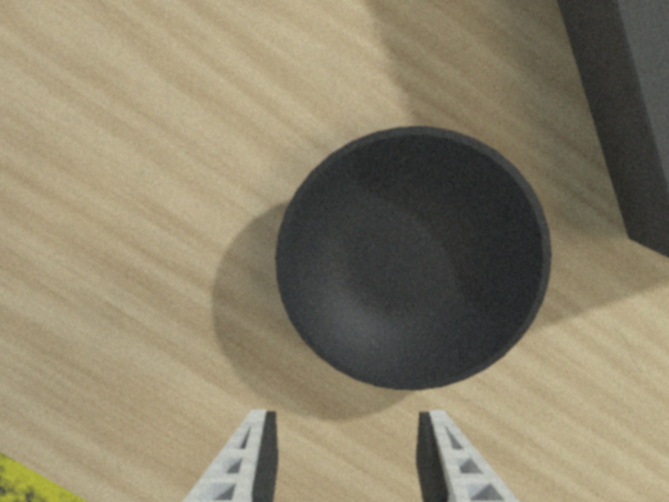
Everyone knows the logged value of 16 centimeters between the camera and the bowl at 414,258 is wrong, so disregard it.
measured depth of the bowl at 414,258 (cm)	22
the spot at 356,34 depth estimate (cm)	21
